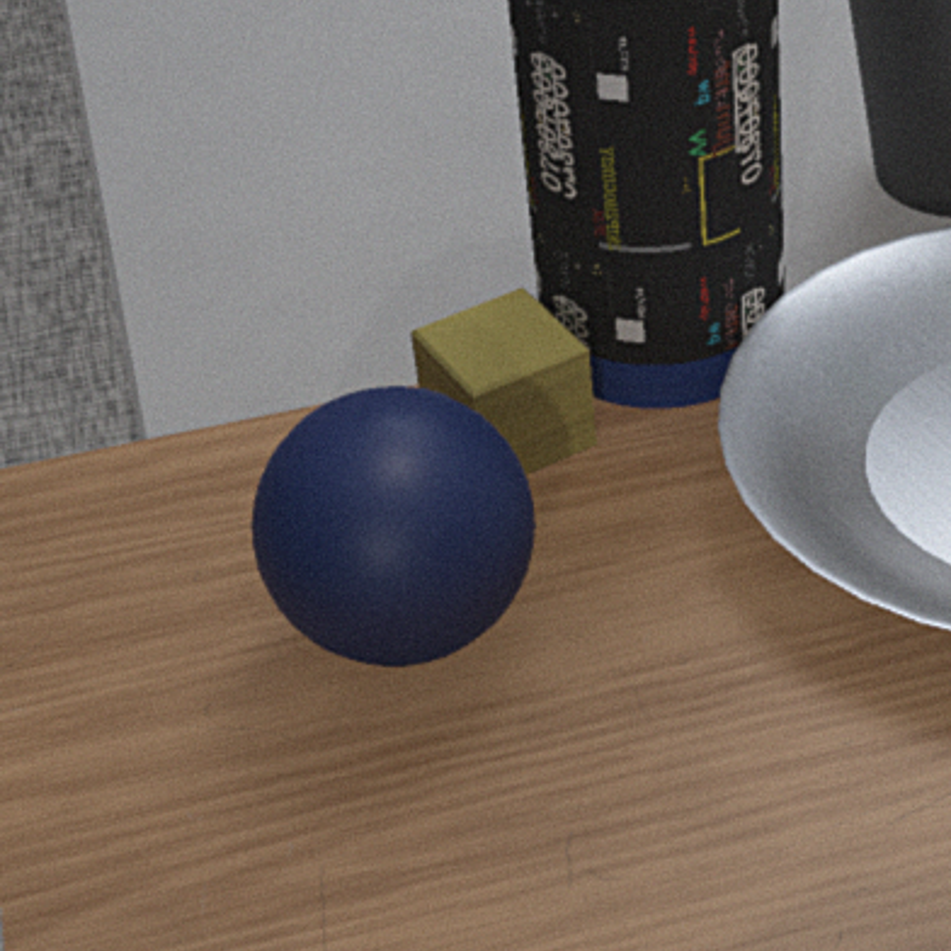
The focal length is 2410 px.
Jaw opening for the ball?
0.065 m.
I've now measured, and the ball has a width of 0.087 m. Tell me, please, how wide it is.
0.087 m.
